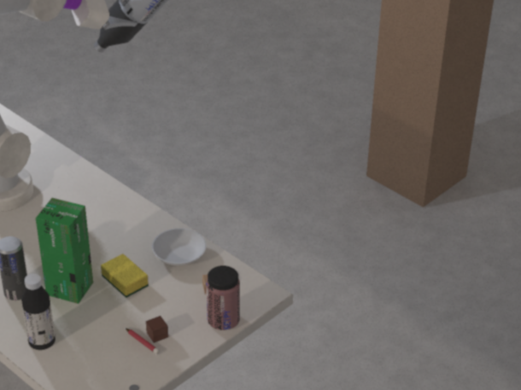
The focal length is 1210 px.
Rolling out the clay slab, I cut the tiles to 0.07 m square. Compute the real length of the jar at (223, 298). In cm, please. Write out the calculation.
Distance ≈ 236.0 cm
Opposite edges: (222, 265), (222, 329)
Size in the image = 329 − 265 = 64 px
Real size = distance × size in the image ÷ focal length = 236.0 × 64 ÷ 1210 = 12.5 cm
